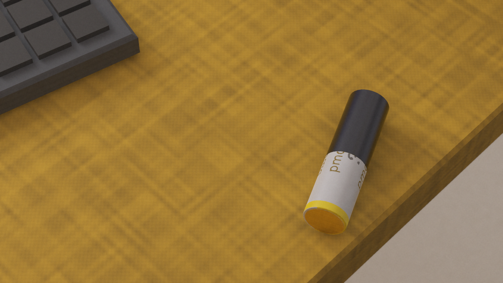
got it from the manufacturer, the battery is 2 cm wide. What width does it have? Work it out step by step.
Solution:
Real size = 2.0 cm (your figure)
No estimate is needed, so the answer is 2.0 cm.
